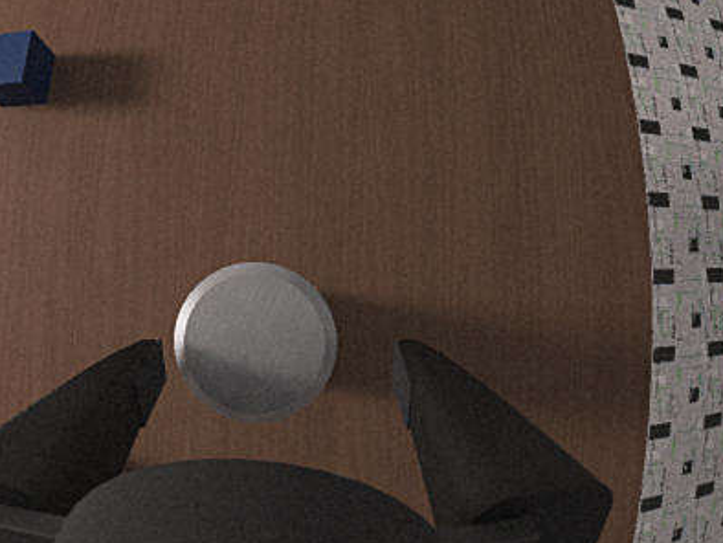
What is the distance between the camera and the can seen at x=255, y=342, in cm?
16 centimeters

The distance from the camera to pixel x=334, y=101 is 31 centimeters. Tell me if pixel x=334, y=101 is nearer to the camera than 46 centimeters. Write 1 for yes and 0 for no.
1

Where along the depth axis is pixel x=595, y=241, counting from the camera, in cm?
32 centimeters

